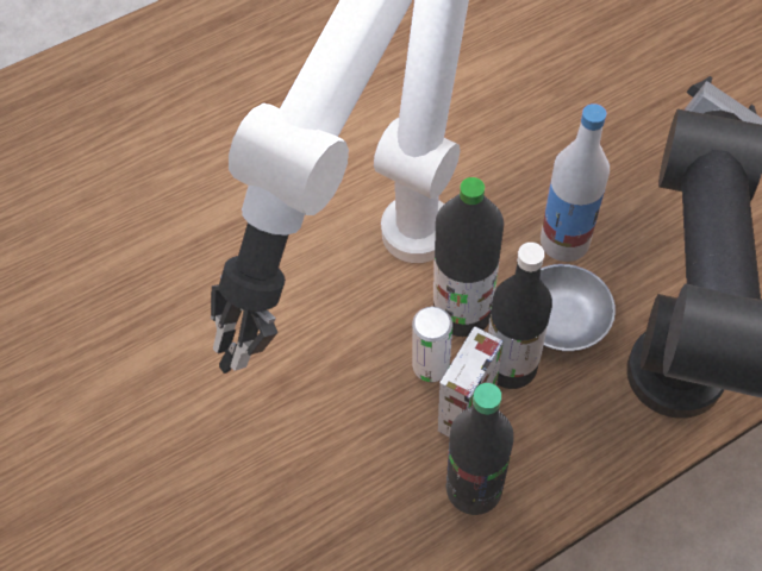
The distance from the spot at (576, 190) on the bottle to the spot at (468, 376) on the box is 0.31m.
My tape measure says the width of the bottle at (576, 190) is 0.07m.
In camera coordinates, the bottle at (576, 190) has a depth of 1.33m.
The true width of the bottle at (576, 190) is 0.07m.
